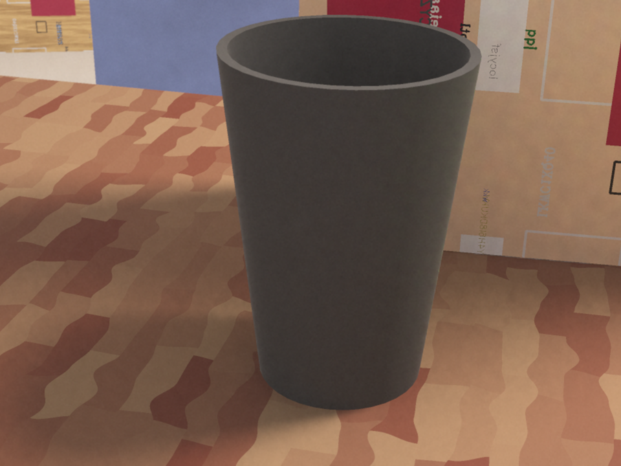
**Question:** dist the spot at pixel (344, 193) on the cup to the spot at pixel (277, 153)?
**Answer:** 0.8 inches

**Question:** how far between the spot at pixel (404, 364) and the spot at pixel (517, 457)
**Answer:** 1.7 inches

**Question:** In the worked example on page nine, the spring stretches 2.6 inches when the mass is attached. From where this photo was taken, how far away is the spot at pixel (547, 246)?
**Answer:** 15.6 inches

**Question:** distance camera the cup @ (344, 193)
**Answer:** 10.7 inches

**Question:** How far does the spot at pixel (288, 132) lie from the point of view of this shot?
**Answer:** 10.5 inches

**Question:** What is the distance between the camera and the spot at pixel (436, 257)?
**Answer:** 11.8 inches

